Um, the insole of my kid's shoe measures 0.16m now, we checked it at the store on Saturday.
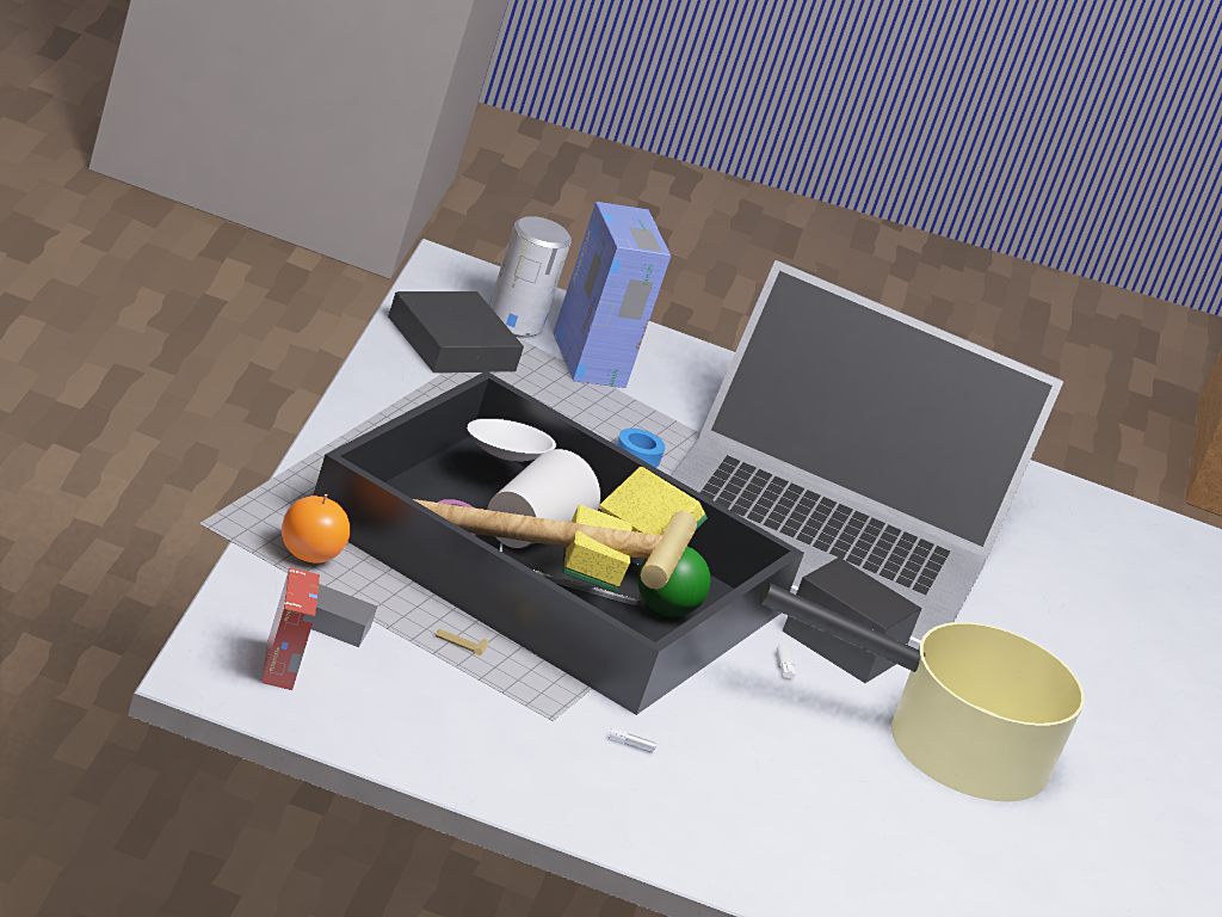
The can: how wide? Around 0.07m, I'd say.
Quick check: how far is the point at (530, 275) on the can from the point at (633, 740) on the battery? It comes to 0.77m.
